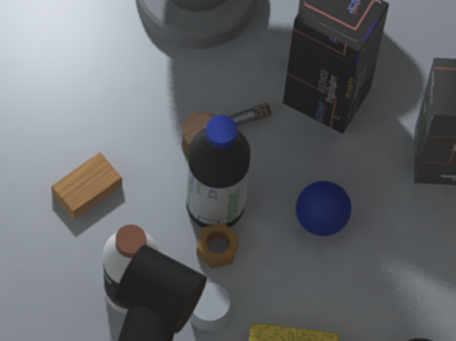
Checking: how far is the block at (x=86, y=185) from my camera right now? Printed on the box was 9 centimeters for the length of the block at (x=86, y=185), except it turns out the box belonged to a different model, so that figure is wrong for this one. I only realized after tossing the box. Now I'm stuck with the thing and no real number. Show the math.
True span ≈ 6.6 cm
Endpoints: (61, 204), (112, 167)
Span in the image = √((112 - 61)² + (204 - 167)²) = 63 px
Focal length ≈ 2230 px
Depth = focal length · true span / span in the image = 2230 · 6.6 / 63 = 233.6 cm
